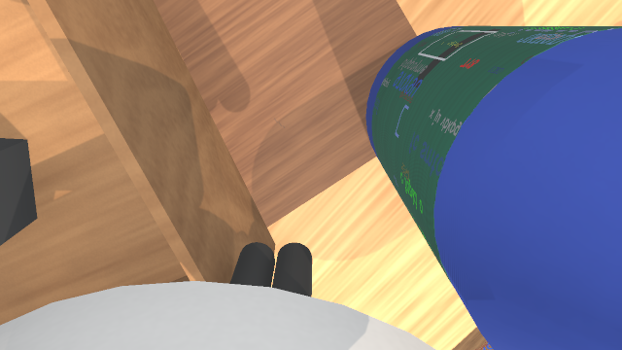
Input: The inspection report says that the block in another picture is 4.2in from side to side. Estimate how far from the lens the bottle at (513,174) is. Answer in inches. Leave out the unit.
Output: 2.5
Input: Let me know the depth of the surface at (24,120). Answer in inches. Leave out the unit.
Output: 6.6
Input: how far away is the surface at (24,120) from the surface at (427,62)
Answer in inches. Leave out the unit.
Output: 5.6
